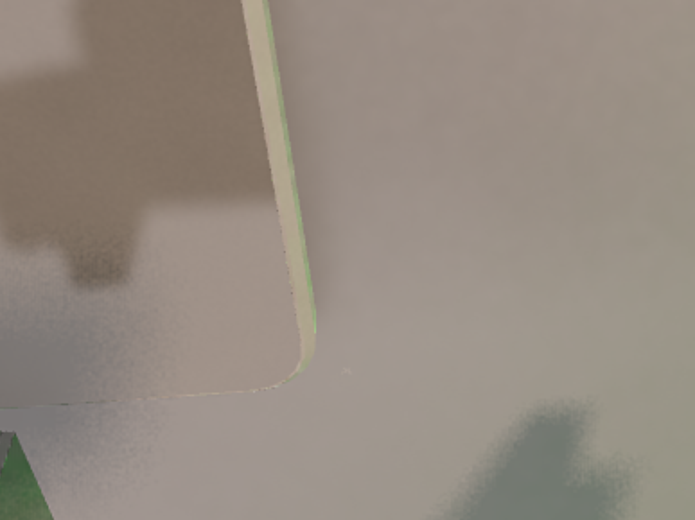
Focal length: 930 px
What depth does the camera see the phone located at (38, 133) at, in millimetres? Roughly 110 millimetres
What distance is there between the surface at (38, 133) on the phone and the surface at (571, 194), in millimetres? Roughly 69 millimetres
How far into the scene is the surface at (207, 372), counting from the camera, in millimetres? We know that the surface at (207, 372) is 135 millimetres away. 135 millimetres
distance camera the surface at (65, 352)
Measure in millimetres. Roughly 132 millimetres
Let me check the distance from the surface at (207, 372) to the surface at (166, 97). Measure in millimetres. Roughly 45 millimetres
